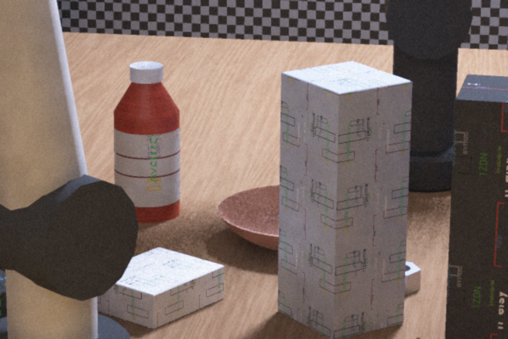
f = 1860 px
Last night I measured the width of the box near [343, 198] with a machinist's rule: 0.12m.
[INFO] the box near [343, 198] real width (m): 0.12
